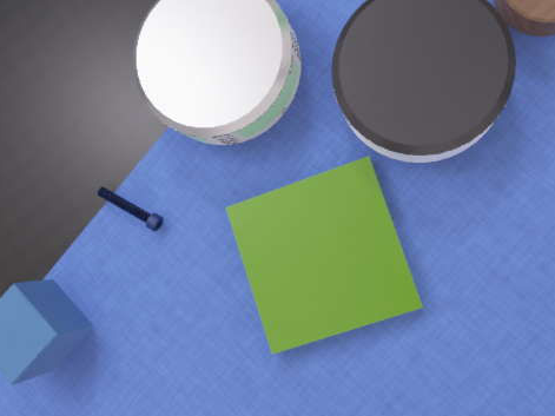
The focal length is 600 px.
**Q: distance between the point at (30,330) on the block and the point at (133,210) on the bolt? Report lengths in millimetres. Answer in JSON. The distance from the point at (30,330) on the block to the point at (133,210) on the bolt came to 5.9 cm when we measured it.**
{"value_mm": 59}

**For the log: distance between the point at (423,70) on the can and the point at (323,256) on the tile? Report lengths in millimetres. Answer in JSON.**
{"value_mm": 75}

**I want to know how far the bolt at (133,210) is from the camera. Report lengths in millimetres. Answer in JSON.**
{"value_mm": 244}

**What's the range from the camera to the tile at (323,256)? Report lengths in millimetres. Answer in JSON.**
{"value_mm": 225}

